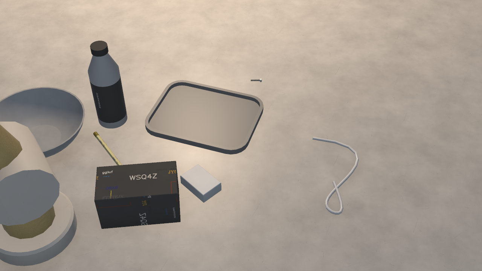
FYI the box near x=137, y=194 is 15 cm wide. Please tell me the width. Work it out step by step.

Physical size = 15.0 cm (from the question)
So the width is 15.0 cm.
